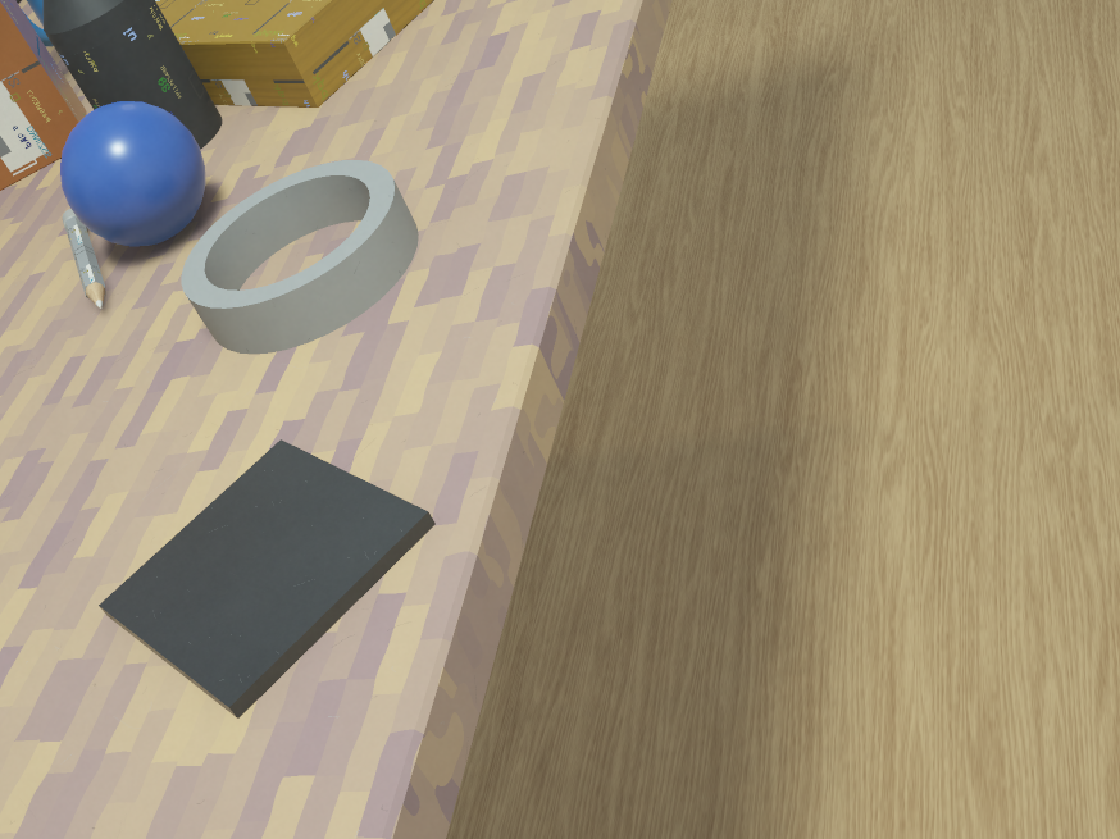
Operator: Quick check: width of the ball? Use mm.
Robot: 64
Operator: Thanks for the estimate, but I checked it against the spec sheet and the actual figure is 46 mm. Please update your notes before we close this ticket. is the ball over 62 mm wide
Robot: No.
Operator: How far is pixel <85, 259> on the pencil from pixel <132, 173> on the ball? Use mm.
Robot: 45
